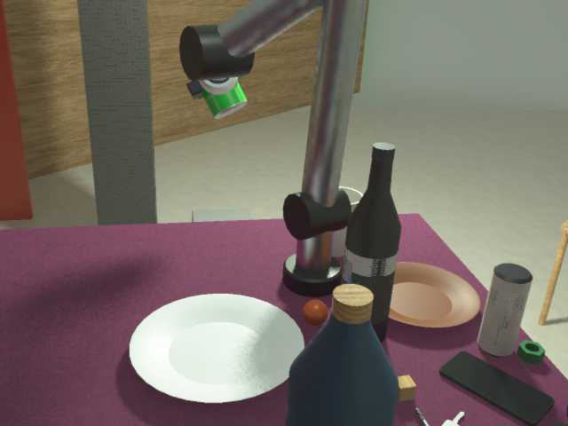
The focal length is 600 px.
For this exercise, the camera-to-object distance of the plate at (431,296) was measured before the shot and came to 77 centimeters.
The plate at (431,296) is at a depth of 77 centimeters.
